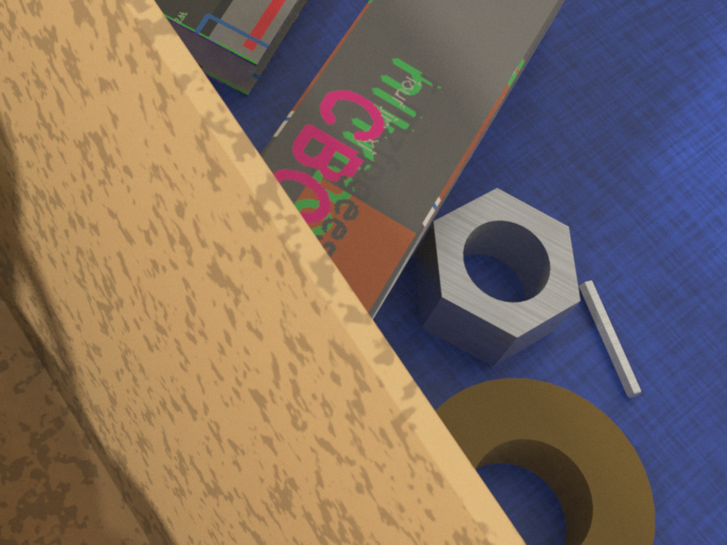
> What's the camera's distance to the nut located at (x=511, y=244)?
I'd say 0.397 m.
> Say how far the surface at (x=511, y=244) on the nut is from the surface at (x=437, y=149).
Around 0.085 m, point to point.
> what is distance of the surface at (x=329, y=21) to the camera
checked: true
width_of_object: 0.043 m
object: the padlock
It's roughly 0.429 m from the lens.
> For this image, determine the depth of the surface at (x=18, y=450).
Roughly 0.347 m from the viewpoint.
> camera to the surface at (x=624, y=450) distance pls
The depth is 0.367 m.
